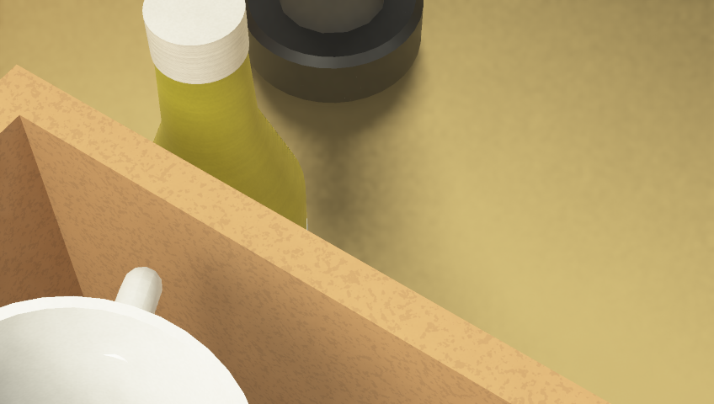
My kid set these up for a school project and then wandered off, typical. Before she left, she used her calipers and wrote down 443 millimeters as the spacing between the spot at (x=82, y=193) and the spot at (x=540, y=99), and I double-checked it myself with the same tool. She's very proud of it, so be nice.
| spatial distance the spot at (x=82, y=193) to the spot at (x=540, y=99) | 443 millimeters |
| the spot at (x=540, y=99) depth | 854 millimeters |
